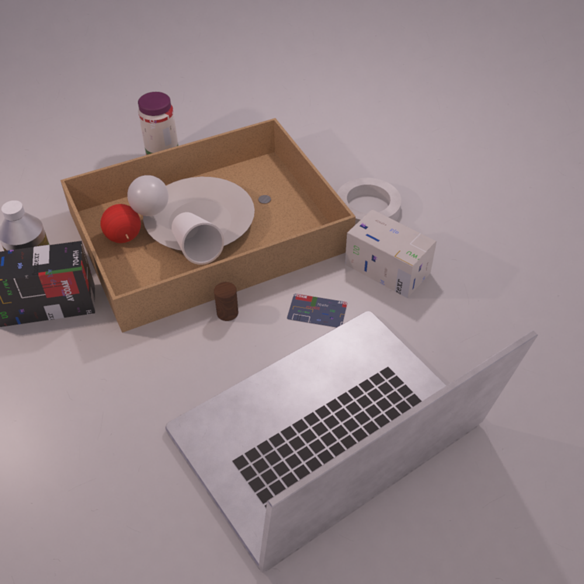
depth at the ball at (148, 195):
1194 mm
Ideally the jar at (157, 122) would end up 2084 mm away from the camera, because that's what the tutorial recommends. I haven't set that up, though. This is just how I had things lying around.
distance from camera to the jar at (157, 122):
1293 mm
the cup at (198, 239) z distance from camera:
1222 mm
